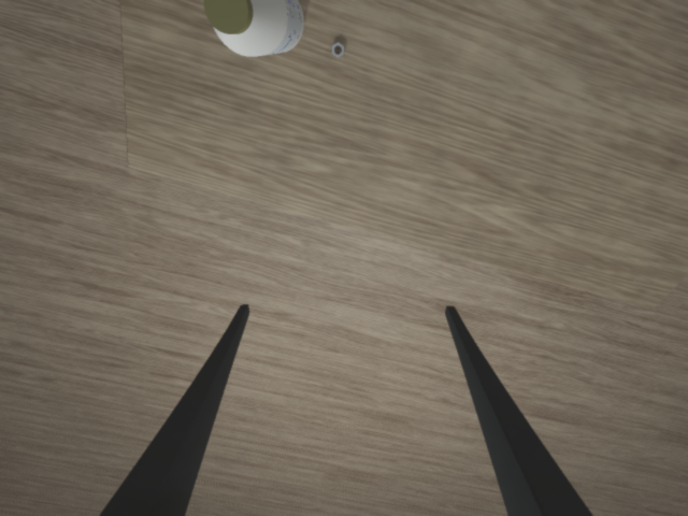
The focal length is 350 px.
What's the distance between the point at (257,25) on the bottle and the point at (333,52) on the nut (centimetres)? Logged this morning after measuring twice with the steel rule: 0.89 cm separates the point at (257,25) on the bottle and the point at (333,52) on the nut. Roughly 14.5 cm. The 0.89 cm figure must have the wrong number or unit.
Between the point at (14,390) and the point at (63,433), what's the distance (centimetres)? 40.1 cm or so.
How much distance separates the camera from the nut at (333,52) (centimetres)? I'd say 38.5 cm.
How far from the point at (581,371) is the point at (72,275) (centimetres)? My estimate is 228.2 cm.
